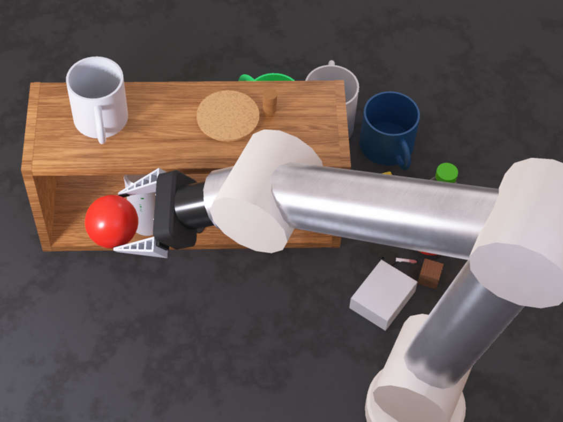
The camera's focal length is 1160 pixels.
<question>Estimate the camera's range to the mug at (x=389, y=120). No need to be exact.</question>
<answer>Its depth is about 75 inches.</answer>
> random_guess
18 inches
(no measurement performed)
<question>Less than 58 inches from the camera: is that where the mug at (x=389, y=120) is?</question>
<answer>No</answer>
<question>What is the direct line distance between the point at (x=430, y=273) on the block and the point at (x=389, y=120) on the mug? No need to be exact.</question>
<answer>It's about 12 inches.</answer>
